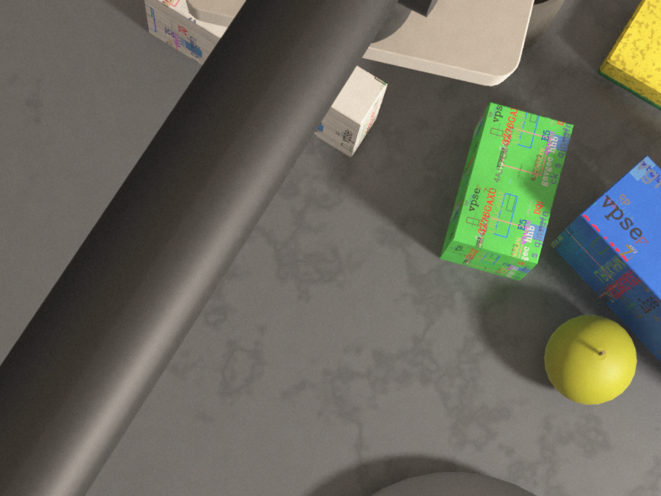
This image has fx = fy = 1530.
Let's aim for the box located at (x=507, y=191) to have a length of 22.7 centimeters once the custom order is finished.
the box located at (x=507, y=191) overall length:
11.5 centimeters
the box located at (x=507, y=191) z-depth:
105.2 centimeters
